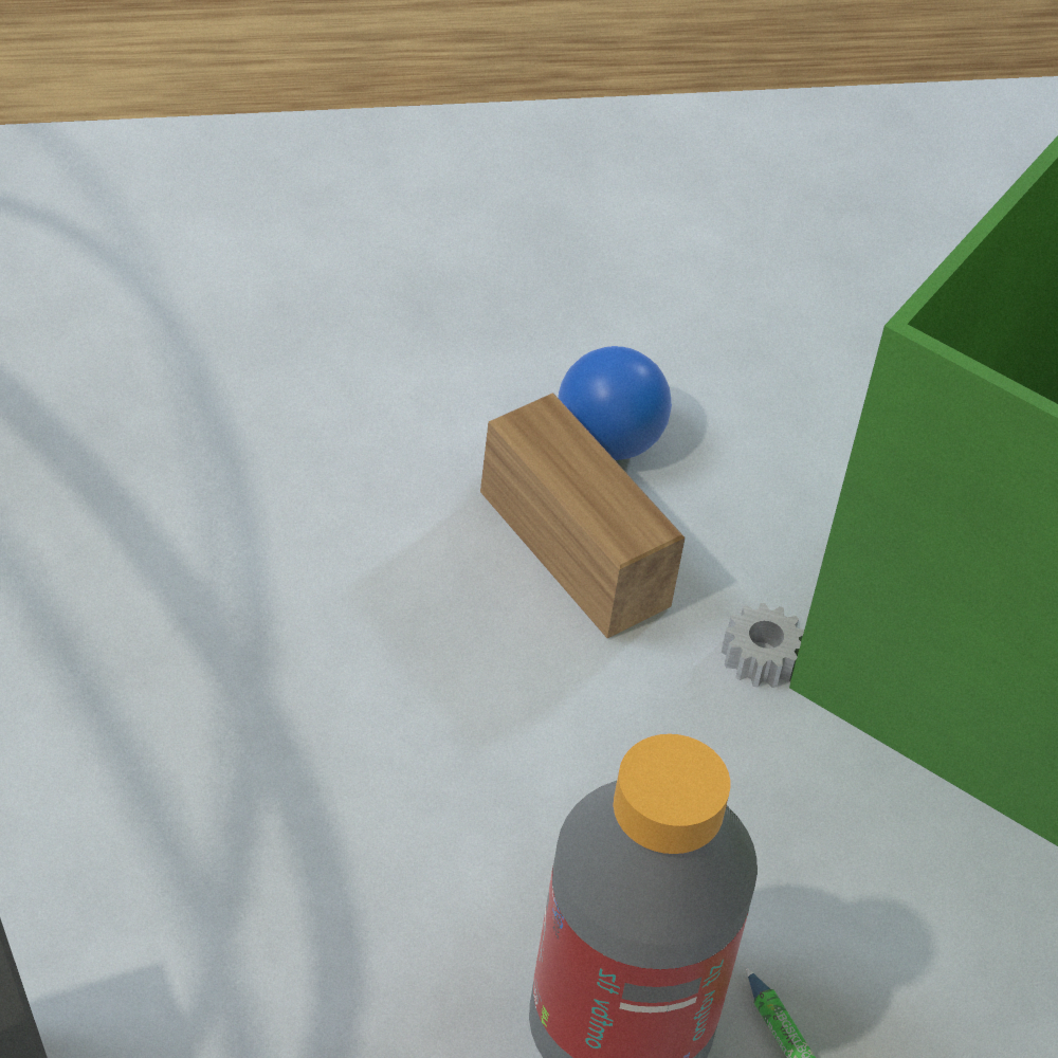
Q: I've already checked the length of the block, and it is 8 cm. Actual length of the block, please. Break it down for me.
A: True size = 8.0 cm (given)
There's nothing to calculate: the length is 8.0 cm.
